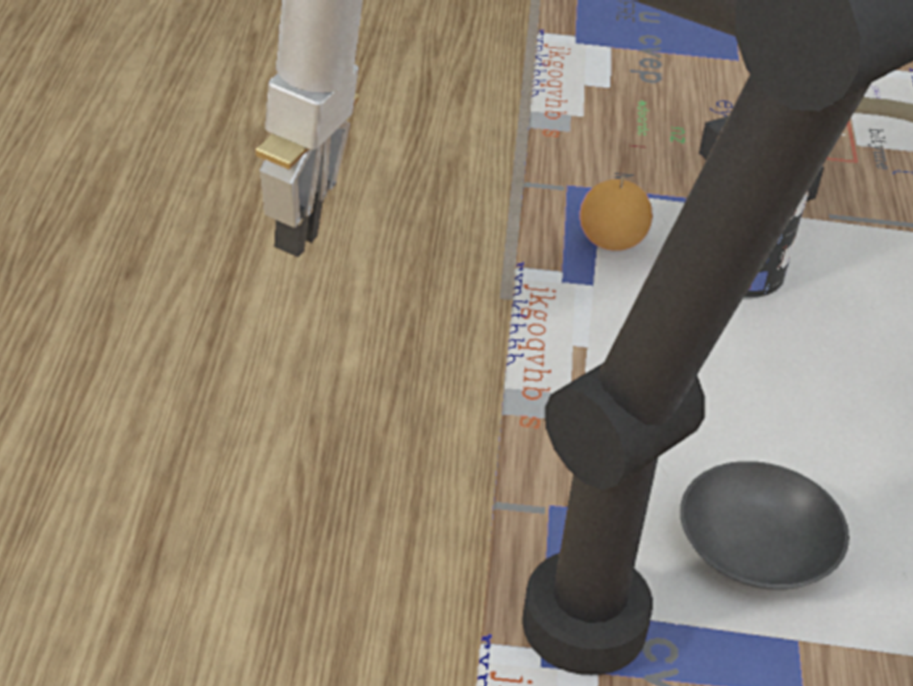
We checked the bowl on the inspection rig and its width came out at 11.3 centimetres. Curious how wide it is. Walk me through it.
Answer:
Physical size = 11.3 cm, as given
Answer: 11.3 cm
